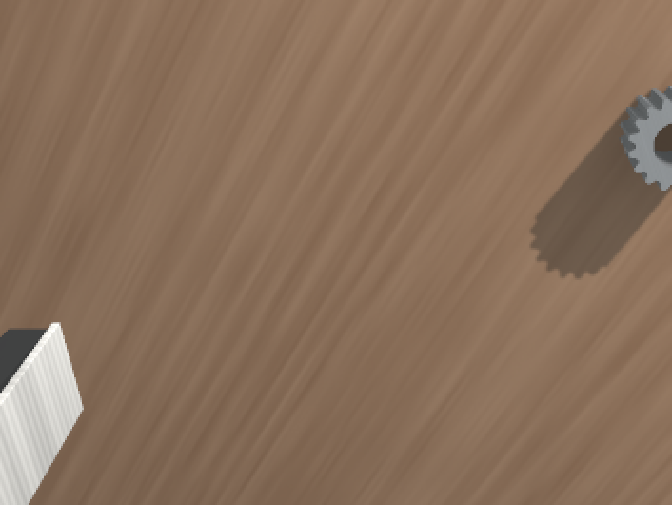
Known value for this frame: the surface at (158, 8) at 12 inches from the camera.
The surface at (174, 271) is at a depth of 14 inches.
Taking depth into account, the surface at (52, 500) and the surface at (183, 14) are 10 inches apart.
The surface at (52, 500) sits 16 inches from the camera.
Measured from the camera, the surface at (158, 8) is 12 inches away.
